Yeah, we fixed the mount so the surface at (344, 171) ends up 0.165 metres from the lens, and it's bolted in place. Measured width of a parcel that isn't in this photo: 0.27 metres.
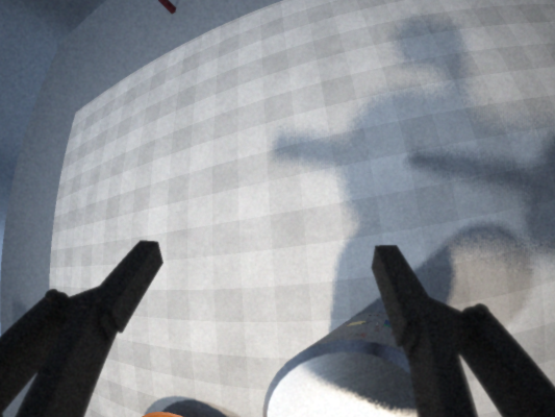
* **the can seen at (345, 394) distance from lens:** 0.067 metres.
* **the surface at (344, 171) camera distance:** 0.165 metres.
